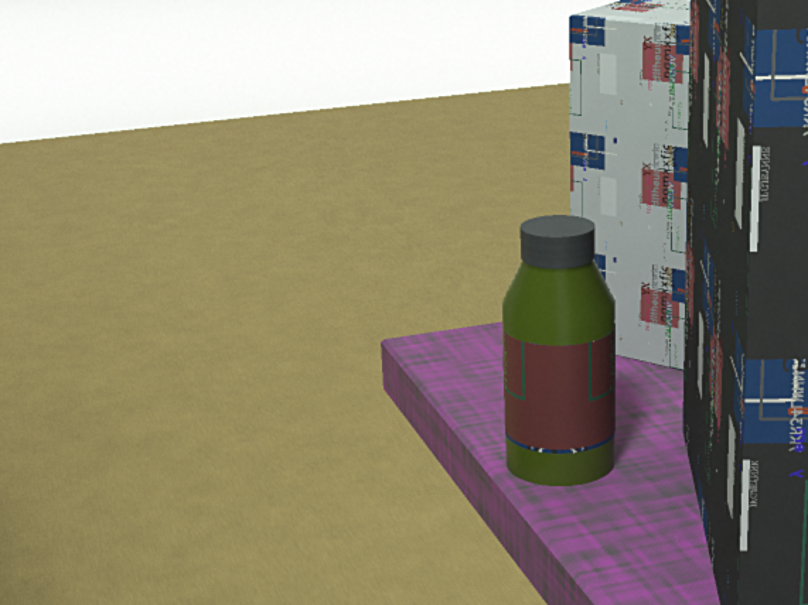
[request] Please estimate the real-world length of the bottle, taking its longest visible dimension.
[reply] About 11.1 centimetres.
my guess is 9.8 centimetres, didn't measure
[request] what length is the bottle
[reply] About 11.1 centimetres.
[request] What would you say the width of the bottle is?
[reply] About 4.5 centimetres.
